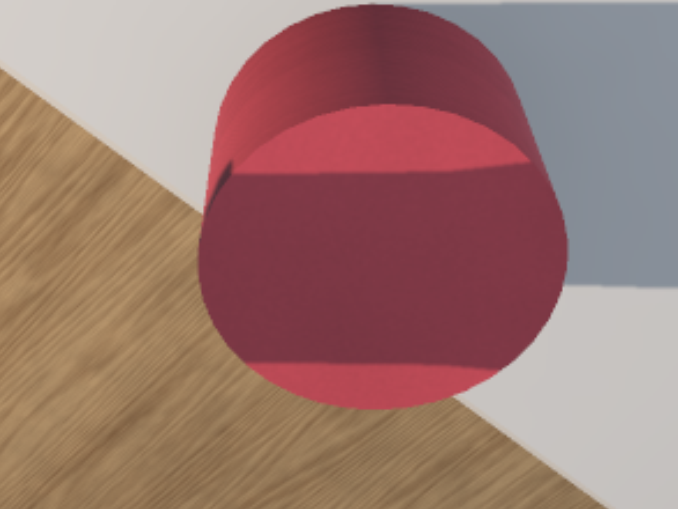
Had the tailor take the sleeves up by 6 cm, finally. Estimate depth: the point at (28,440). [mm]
1088 mm
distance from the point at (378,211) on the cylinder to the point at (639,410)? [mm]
72 mm
